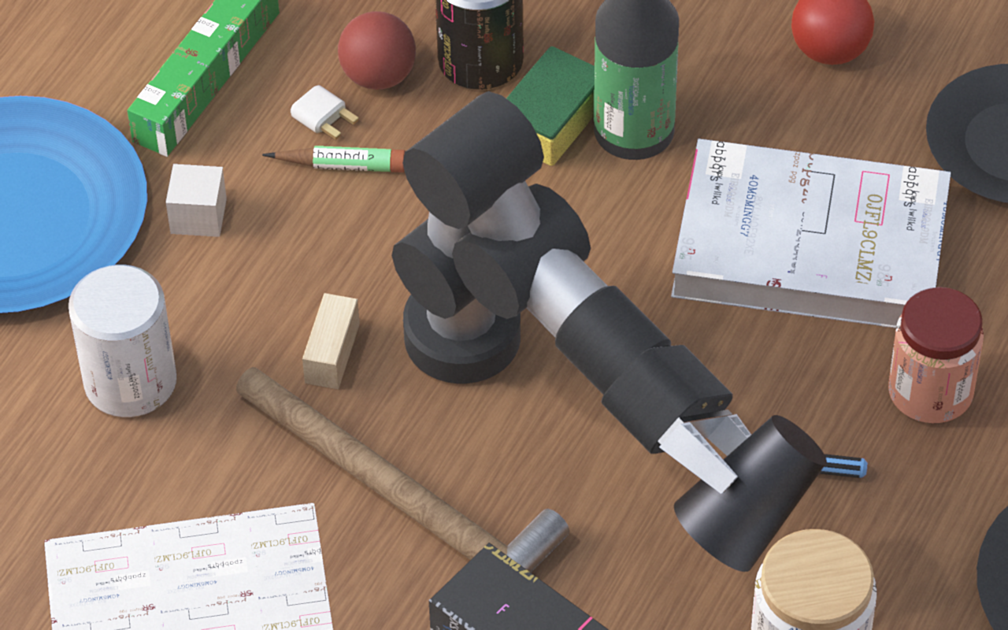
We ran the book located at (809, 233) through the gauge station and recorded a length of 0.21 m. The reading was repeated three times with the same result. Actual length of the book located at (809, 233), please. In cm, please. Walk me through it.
Real size = 21.0 cm (given)
So the length is 21.0 cm.
